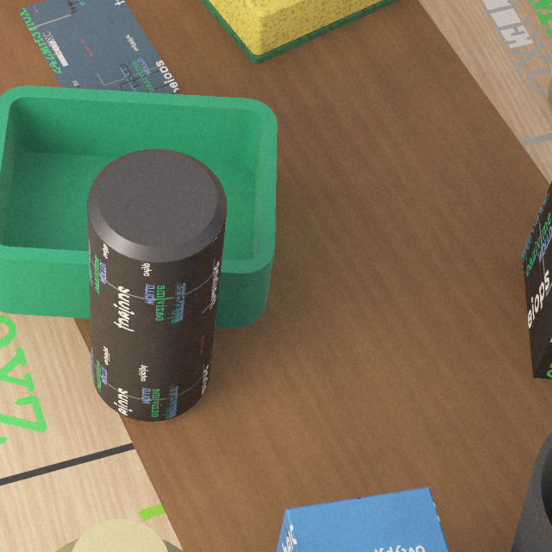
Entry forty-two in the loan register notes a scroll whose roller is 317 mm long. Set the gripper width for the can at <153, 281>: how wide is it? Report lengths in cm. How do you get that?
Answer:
Distance from the camera ≈ 59.4 cm
Opposite edges: (89, 285), (218, 285)
Size in the image = 218 − 89 = 129 px
Focal length ≈ 1510 px
Actual size = distance from the camera × size in the image ÷ focal length = 59.4 × 129 ÷ 1510 = 5.1 cm
